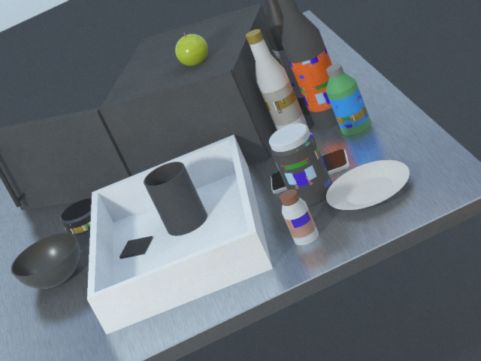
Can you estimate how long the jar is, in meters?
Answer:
About 0.15 m
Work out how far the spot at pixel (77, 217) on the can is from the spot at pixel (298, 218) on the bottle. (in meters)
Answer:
About 0.56 m
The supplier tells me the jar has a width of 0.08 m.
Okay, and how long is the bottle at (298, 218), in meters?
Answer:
About 0.1 m
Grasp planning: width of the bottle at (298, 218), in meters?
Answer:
About 0.04 m
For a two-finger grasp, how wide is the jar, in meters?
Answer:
0.08 m
